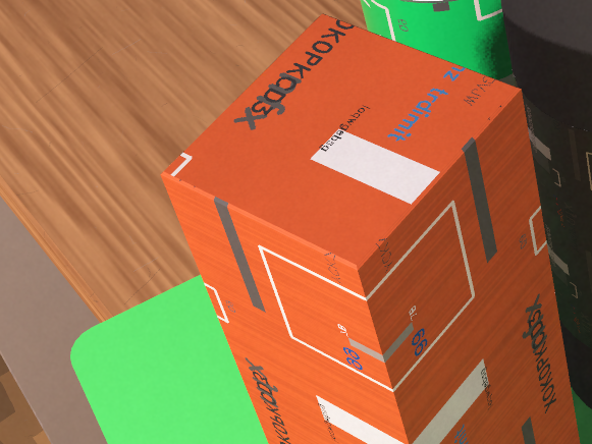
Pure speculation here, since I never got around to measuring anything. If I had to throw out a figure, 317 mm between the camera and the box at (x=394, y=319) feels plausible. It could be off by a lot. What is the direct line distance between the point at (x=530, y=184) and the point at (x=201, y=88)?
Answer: 344 mm
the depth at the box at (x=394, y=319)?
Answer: 414 mm
